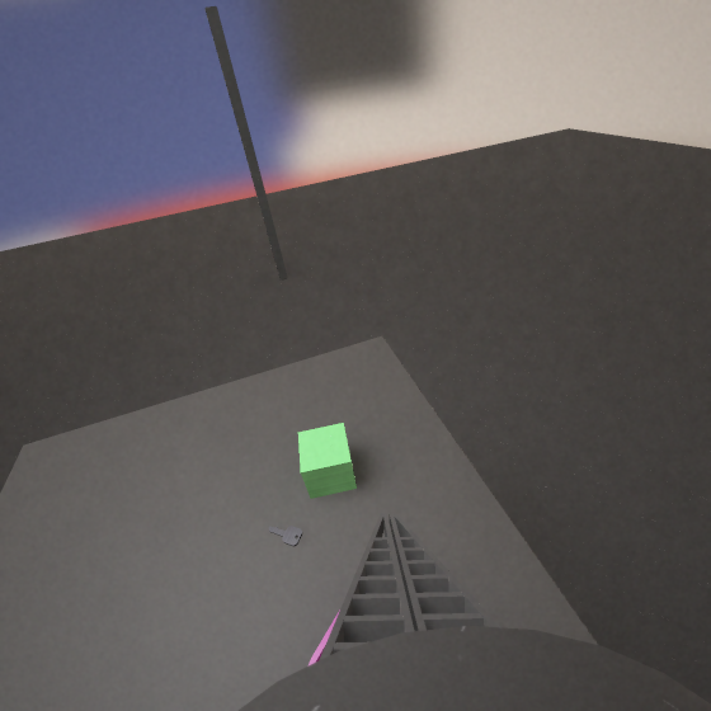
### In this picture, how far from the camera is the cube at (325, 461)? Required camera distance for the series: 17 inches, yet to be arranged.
approx. 16.3 inches

